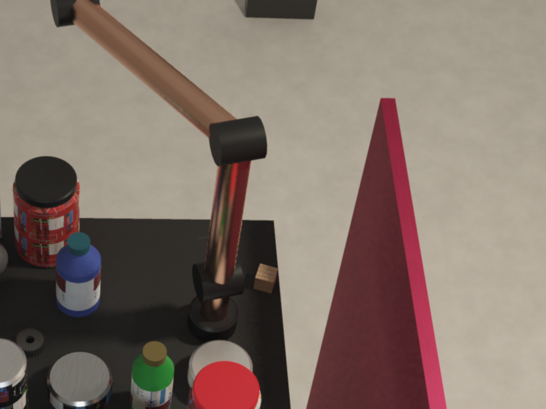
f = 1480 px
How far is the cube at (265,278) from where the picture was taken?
2.07 m.
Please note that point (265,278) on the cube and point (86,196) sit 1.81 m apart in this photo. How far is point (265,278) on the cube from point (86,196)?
1.81 m.
